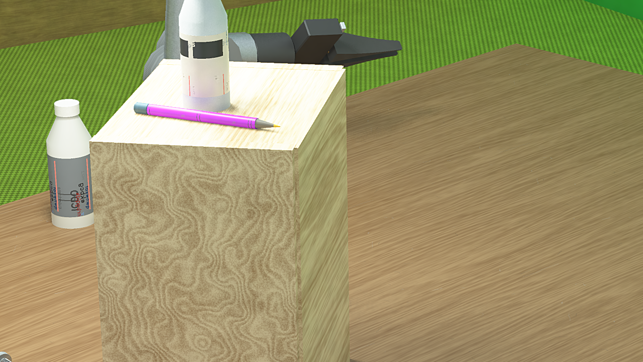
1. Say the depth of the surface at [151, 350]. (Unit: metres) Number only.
1.83
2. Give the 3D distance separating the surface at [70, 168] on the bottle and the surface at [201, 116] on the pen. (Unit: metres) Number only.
0.64
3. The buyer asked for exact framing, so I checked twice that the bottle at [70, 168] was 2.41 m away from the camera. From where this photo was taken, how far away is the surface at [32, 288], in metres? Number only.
2.26
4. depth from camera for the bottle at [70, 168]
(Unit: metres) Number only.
2.41
